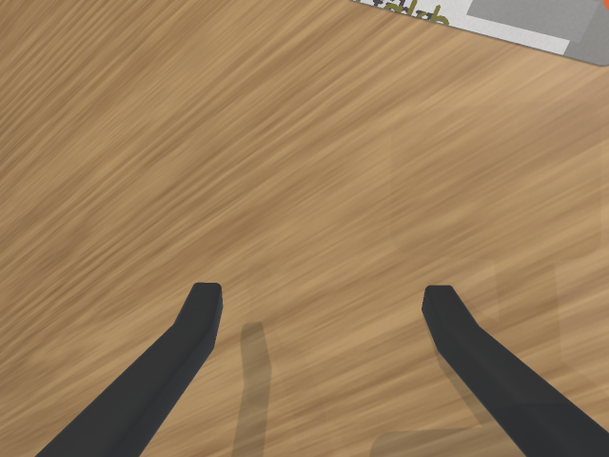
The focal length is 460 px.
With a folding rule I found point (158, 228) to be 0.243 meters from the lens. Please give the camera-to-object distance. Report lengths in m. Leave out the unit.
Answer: 0.243
